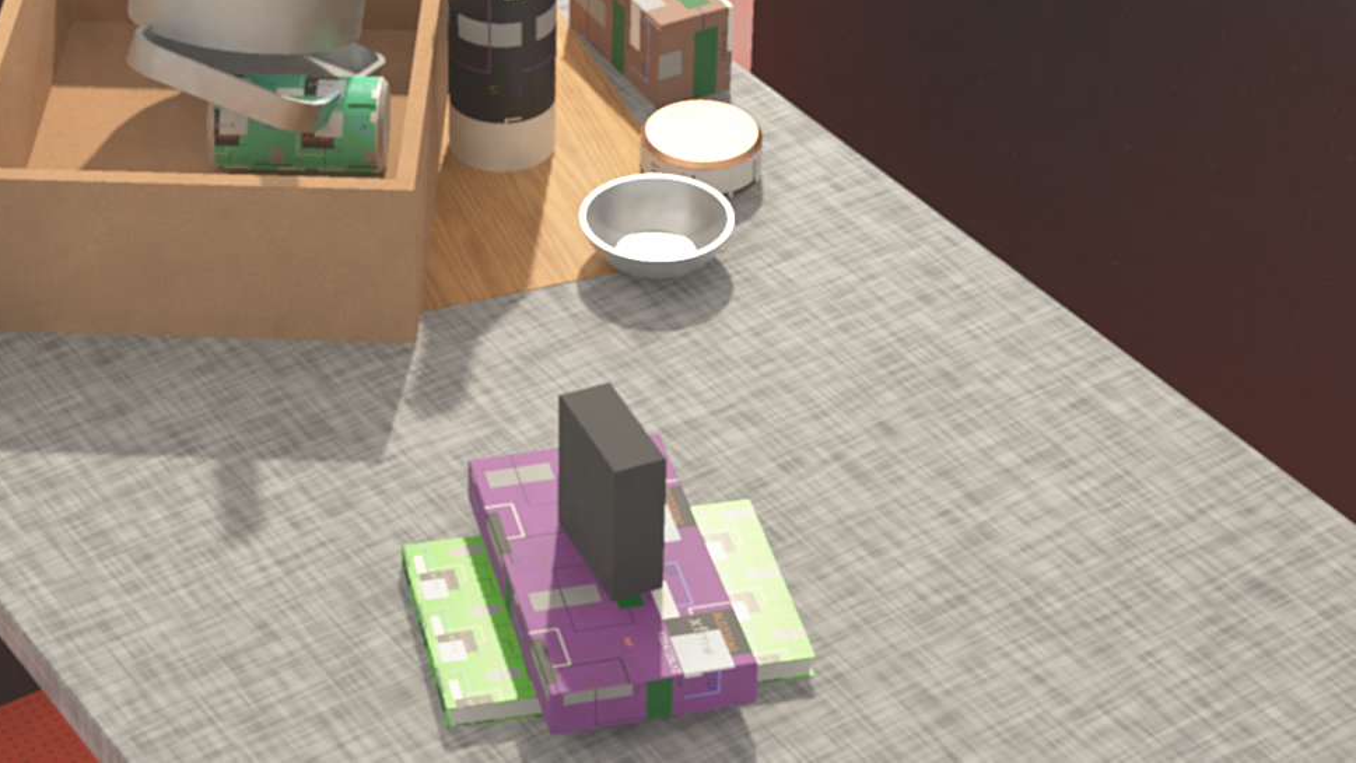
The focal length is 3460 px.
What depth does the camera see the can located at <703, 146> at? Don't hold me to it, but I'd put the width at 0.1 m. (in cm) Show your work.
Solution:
Actual size ≈ 8.6 cm
Endpoints: (642, 127), (760, 162)
Size in pixels = √((760 − 642)² + (162 − 127)²) = 123 px
Depth = focal length × actual size ÷ size in pixels = 3460 × 8.6 ÷ 123 = 241.9 cm
